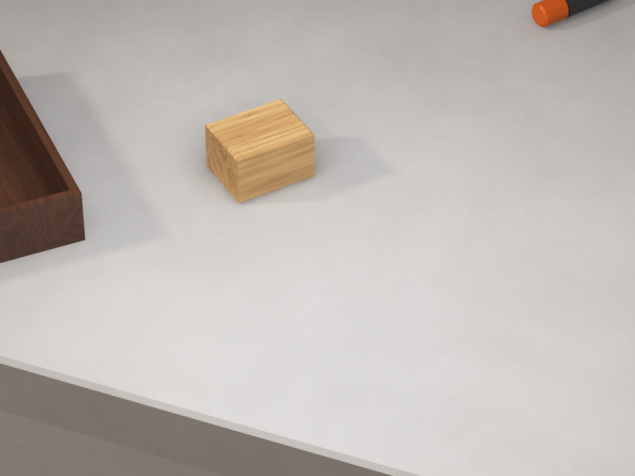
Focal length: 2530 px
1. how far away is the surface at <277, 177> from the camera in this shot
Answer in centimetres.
104.6
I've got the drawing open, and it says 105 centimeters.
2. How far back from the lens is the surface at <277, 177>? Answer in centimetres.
105
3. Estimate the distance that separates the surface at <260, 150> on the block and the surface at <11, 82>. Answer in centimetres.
11.5
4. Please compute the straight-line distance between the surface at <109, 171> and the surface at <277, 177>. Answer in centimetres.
7.2
